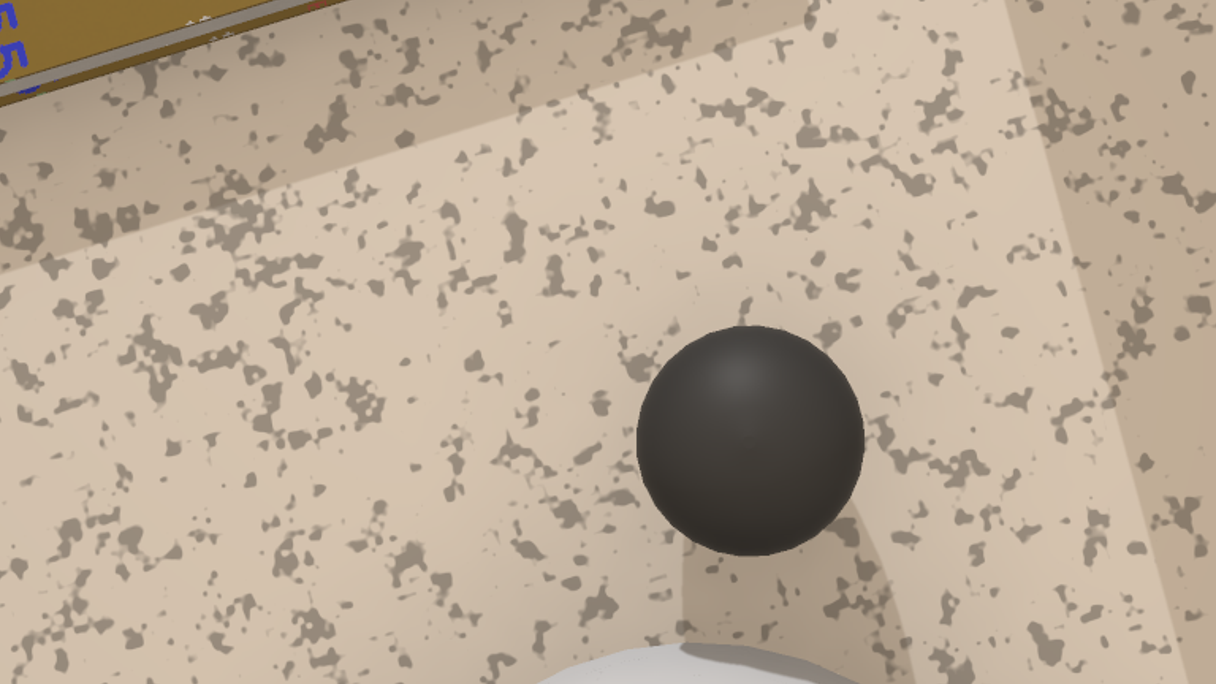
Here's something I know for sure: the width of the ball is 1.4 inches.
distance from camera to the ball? The camera sees the ball at a depth of 10 inches.
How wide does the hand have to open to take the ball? The span of the ball from edge to edge is 1.4 inches.
